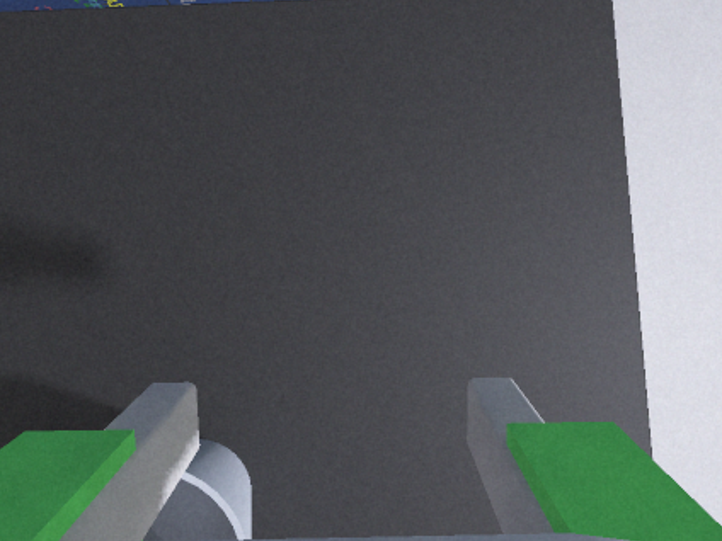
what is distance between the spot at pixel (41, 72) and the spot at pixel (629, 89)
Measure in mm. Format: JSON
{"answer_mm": 1276}

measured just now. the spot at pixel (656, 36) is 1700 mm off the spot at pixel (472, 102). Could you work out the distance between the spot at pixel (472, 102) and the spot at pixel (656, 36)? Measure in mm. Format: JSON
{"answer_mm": 1700}

